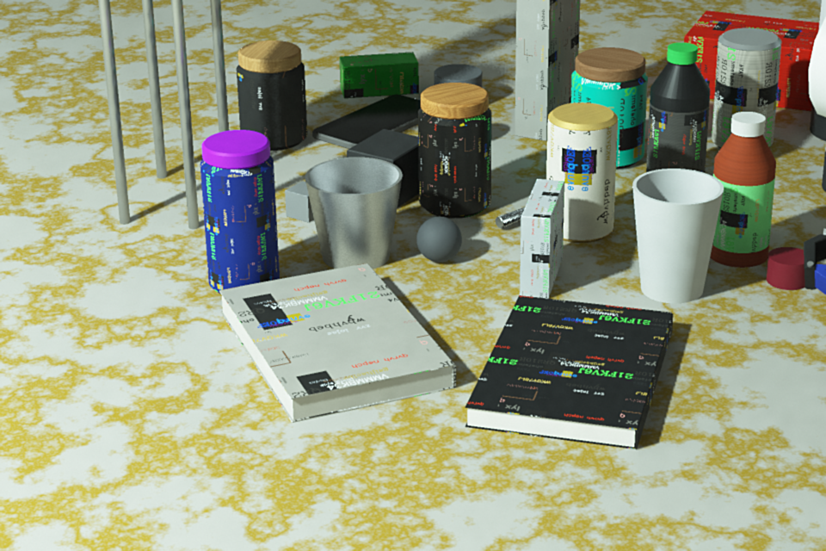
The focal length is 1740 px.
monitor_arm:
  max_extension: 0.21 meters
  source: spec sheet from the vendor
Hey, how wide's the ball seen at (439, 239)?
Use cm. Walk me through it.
Distance ~ 162.2 cm
Endpoints: (423, 255), (454, 224)
Span in the image = sqrt((454 - 423)**2 + (255 - 224)**2) = 44 px
Actual span = distance * span in the image / focal length = 162.2 * 44 / 1740 = 4.1 cm
